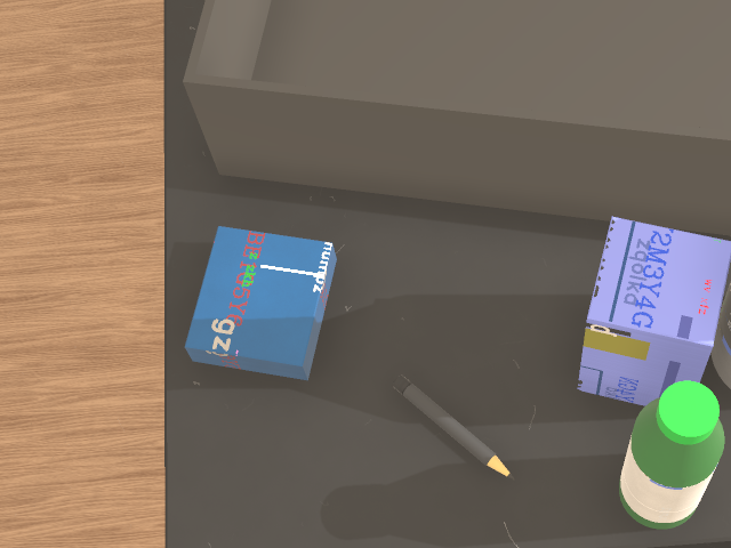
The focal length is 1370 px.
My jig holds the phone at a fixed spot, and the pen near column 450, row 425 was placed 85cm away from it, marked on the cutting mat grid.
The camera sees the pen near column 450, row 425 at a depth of 85cm.
